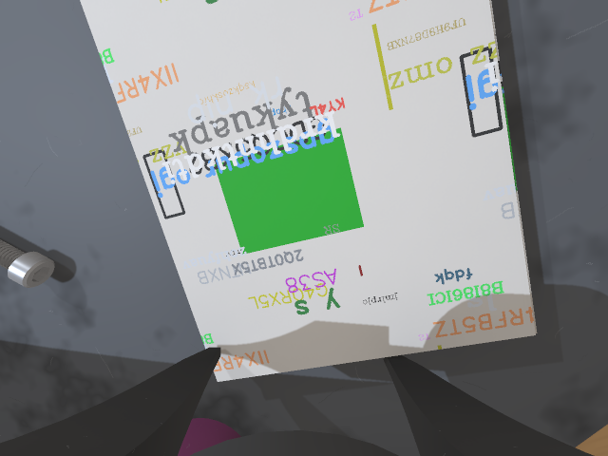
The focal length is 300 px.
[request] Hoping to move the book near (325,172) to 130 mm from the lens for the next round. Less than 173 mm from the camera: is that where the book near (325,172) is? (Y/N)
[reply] Y
